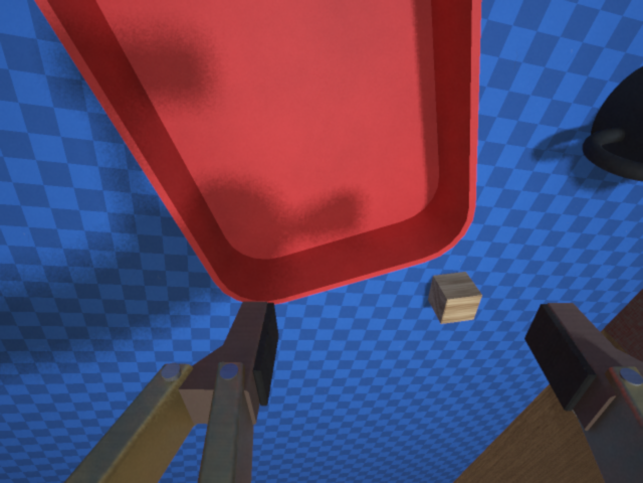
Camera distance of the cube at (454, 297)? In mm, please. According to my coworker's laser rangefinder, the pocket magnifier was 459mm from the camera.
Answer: Approximately 305mm
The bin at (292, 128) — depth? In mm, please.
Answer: Approximately 225mm
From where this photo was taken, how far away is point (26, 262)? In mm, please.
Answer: Approximately 260mm
